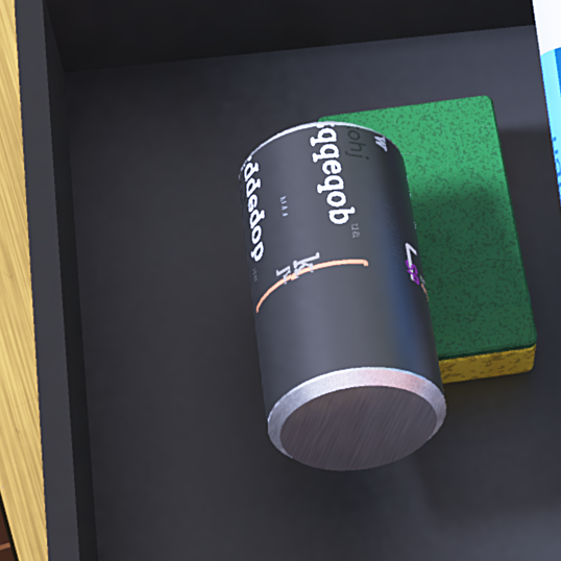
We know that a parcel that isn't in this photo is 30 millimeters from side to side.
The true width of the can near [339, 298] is 65 millimeters.
